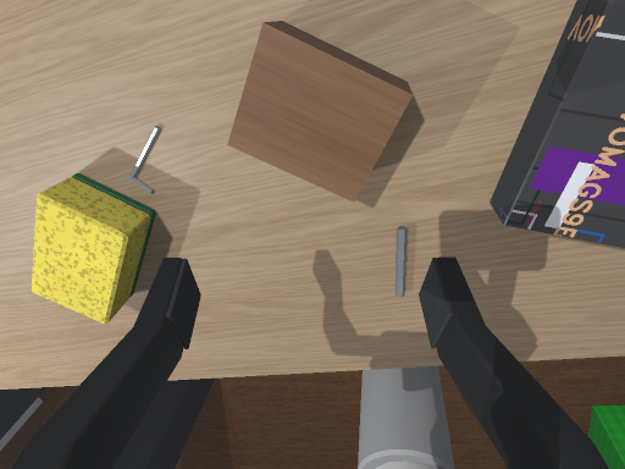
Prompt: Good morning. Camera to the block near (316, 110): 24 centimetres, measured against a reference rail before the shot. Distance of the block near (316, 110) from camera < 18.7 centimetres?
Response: no

